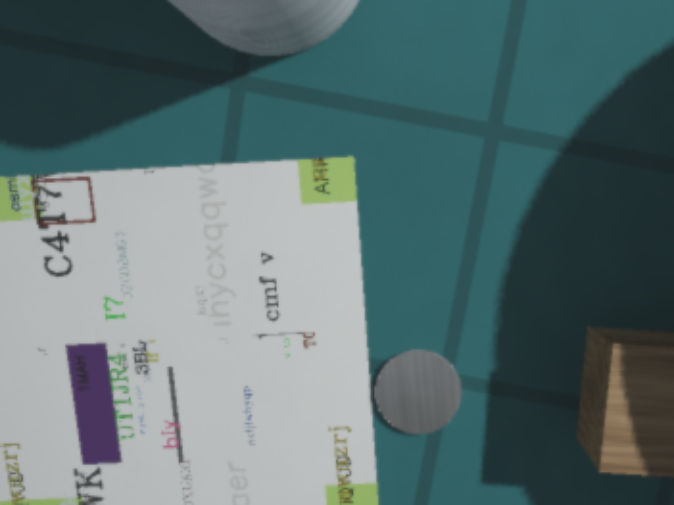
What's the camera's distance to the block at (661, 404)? Approx. 12.6 centimetres
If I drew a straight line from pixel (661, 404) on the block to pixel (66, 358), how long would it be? Approx. 13.9 centimetres
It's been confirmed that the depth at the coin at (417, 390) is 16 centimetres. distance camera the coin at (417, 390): 16 centimetres
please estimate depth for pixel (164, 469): Approx. 17.3 centimetres
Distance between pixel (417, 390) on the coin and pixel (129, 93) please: Approx. 9.8 centimetres
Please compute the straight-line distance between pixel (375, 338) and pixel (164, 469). Approx. 6.4 centimetres
